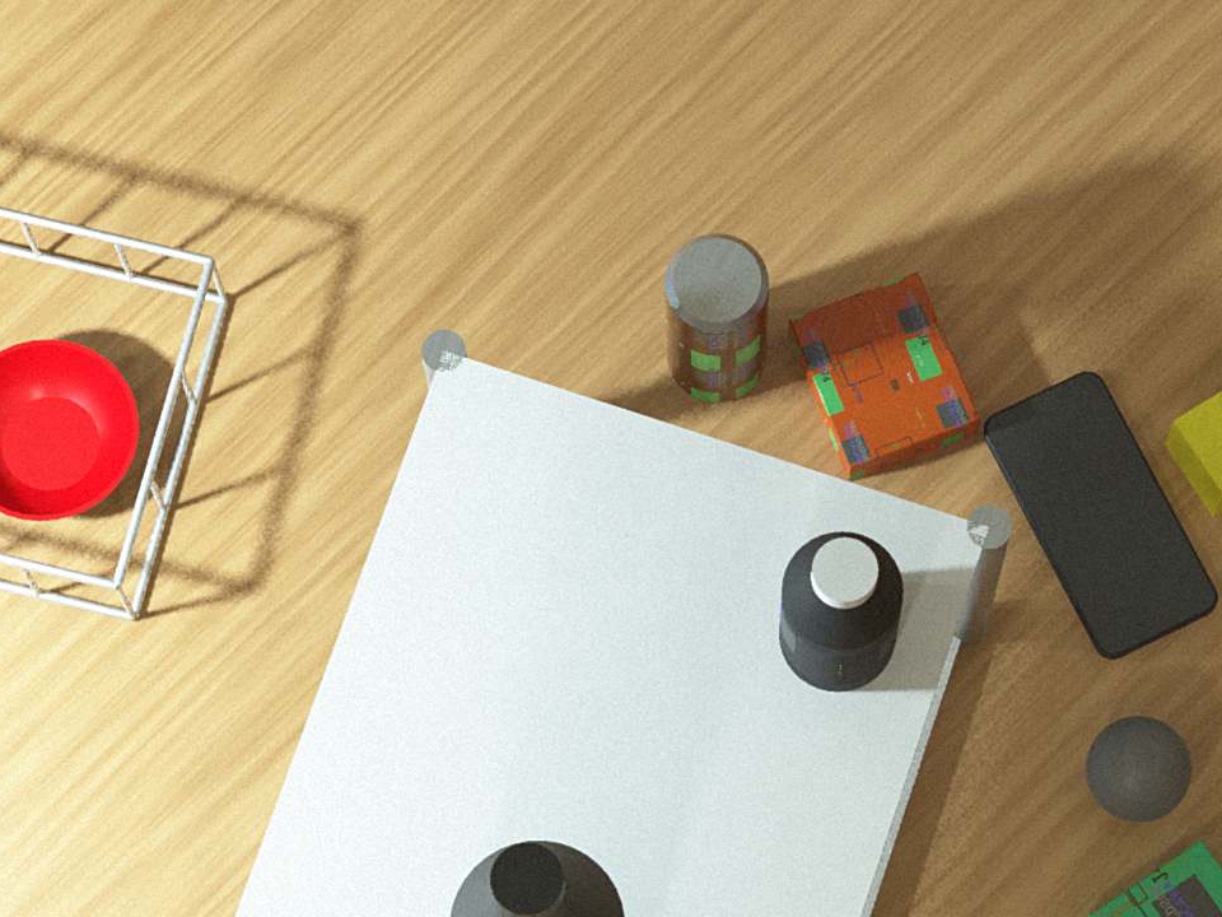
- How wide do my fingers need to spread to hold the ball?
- approx. 0.05m
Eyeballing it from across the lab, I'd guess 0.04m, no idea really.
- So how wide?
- approx. 0.05m
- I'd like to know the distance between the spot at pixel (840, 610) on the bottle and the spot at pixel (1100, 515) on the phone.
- approx. 0.36m
